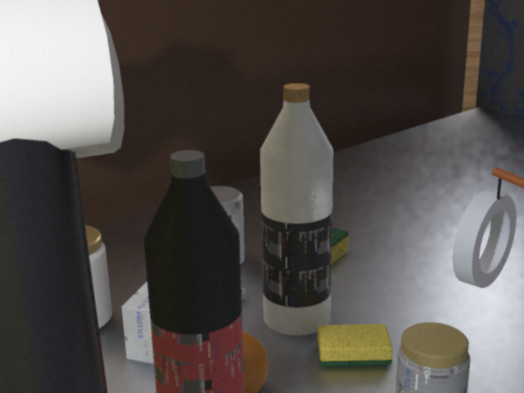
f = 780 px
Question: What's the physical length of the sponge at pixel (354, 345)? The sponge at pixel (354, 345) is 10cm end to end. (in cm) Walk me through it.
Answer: Real span: about 10.0 cm (from the question)
So the length is 10.0 cm.
